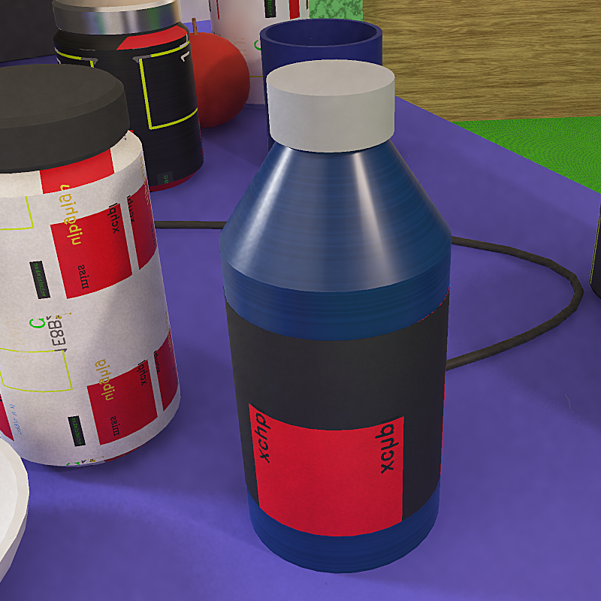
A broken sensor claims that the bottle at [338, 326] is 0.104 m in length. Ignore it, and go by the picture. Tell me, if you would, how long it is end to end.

0.14 m.

